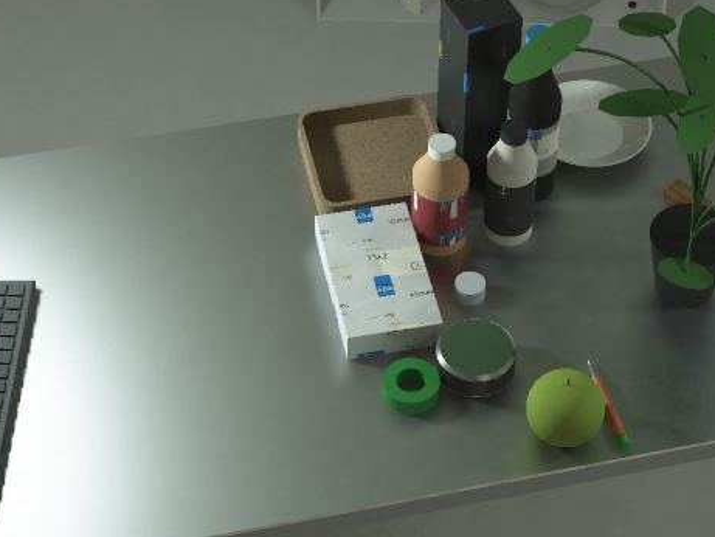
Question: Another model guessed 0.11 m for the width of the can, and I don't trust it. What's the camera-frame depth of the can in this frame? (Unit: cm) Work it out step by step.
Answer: Actual size ≈ 8.3 cm
Edge pixels: (436, 358), (515, 358)
Size in the image = 515 - 436 = 79 px
Focal length ≈ 2060 px
Distance = focal length · actual size / size in the image = 2060 · 8.3 / 79 = 216.4 cm
